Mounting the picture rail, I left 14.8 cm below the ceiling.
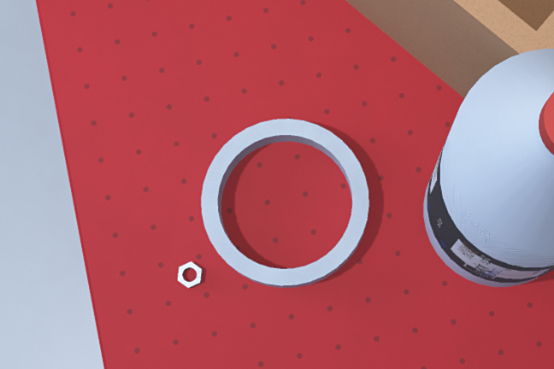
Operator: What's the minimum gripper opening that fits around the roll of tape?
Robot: 9.4 cm
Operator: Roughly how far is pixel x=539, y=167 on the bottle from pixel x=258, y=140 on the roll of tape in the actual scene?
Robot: 28.9 cm
